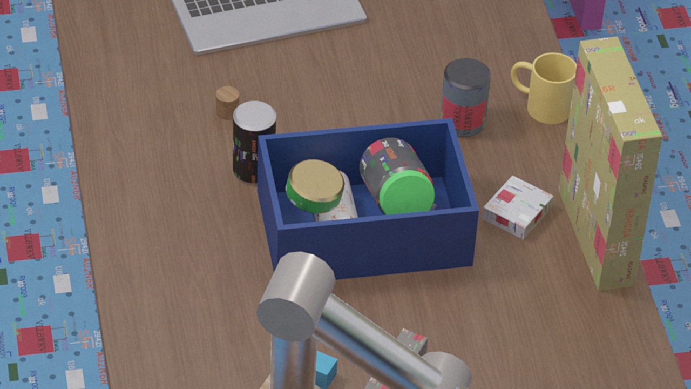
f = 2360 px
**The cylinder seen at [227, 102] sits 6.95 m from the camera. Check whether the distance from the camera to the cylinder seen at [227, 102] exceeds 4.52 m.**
yep

